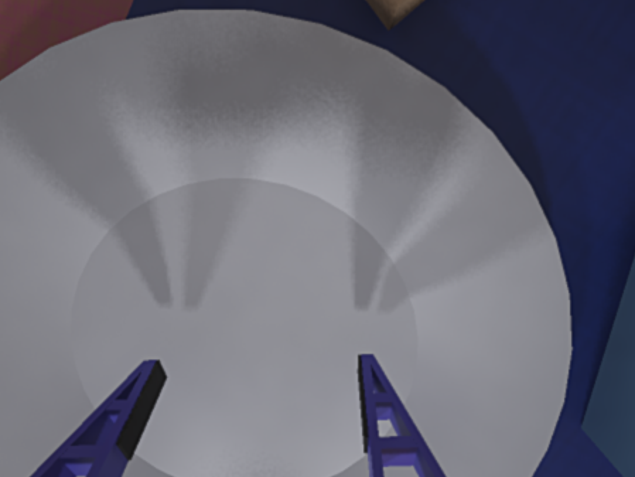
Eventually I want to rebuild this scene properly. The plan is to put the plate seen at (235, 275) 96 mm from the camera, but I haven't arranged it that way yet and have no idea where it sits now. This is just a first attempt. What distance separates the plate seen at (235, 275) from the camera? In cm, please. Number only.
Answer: 12.2
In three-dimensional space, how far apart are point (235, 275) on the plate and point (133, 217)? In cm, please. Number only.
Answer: 4.1
